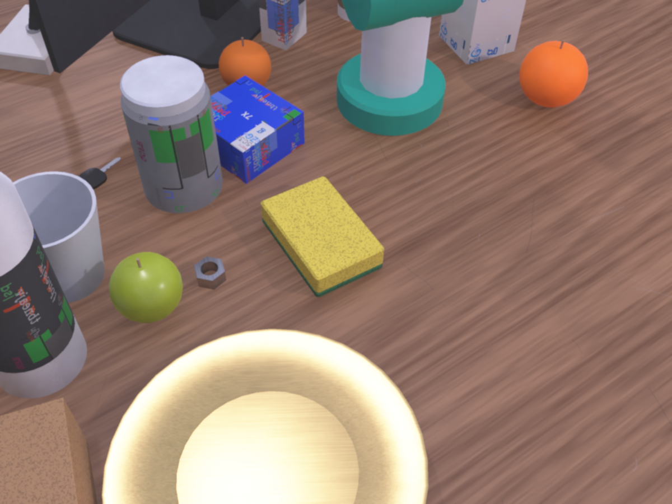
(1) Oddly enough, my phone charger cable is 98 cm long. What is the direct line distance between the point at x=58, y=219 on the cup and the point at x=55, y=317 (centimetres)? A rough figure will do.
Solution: 14 cm.
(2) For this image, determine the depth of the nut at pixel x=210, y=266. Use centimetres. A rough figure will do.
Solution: 68 cm.
